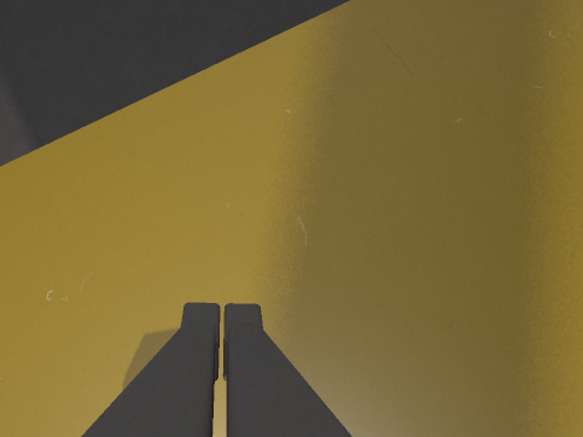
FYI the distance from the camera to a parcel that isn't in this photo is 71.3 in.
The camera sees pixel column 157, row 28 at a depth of 49.7 in.
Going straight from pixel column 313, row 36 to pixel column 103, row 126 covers 5.1 in.
